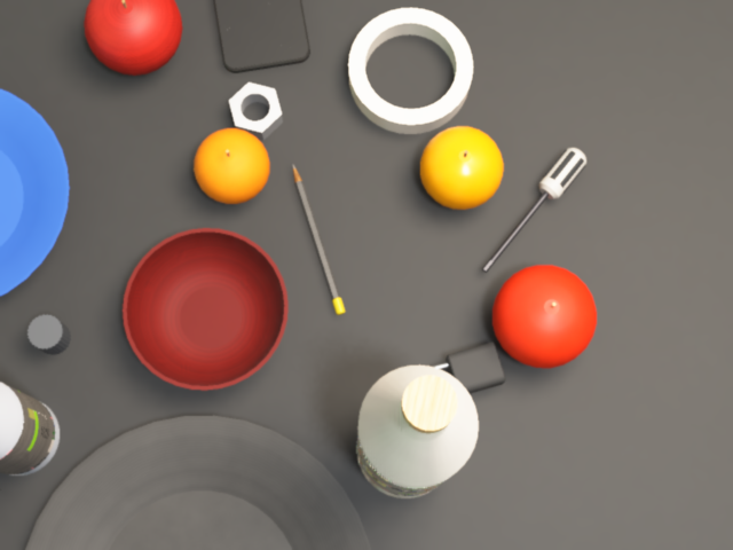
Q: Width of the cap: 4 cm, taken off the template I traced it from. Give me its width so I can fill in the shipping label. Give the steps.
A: Actual span = 4.0 cm (as stated)
No estimate is needed, so the answer is 4.0 cm.
